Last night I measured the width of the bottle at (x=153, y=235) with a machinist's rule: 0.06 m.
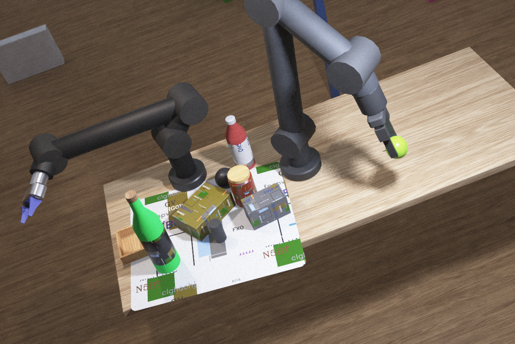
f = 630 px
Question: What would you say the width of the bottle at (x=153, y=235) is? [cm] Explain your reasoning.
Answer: Real size = 6.0 cm (your figure)
No estimate is needed, so the answer is 6.0 cm.
